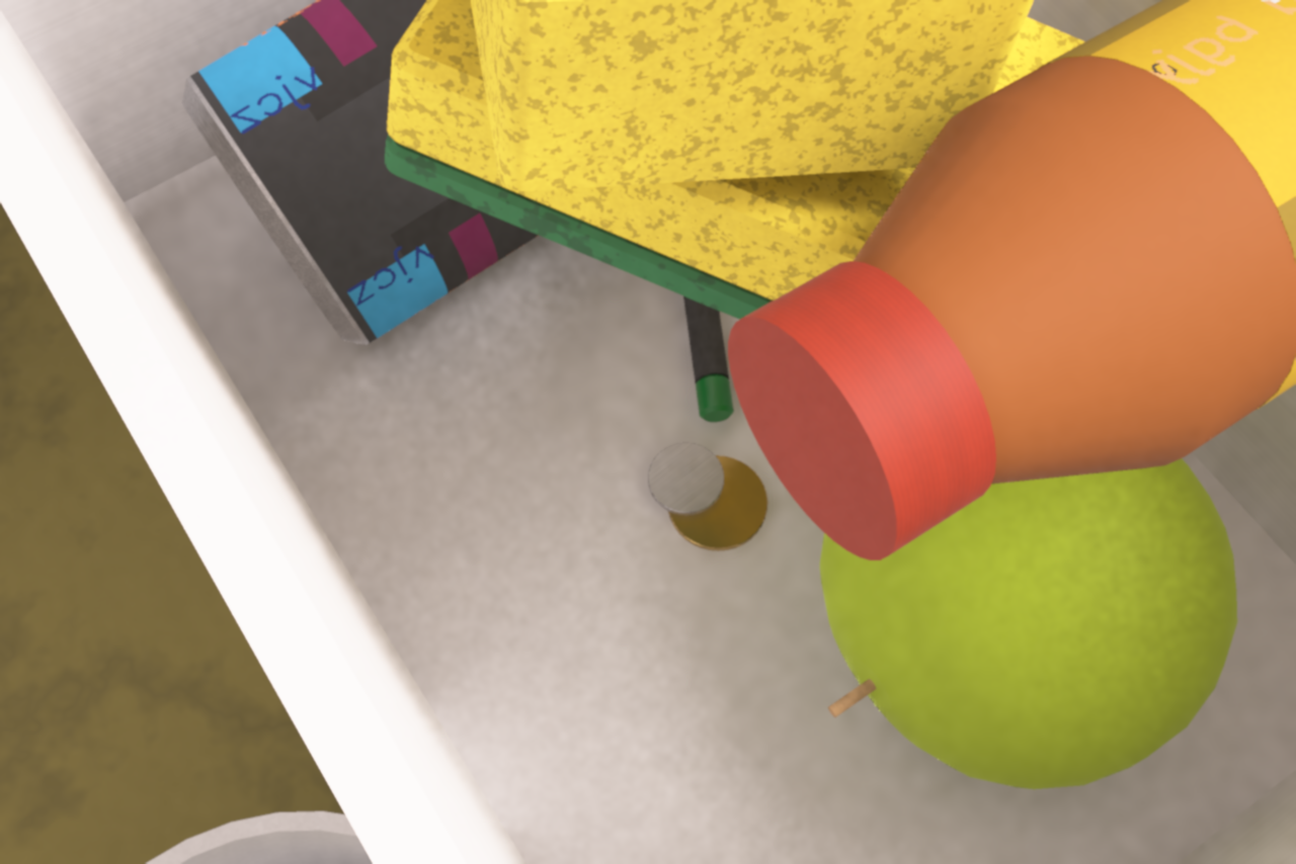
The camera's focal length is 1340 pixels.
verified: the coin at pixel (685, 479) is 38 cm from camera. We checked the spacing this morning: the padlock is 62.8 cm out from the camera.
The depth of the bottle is 15.4 cm.
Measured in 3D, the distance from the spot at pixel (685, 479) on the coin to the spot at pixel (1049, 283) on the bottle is 23.1 cm.
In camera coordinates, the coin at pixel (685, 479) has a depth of 38 cm.
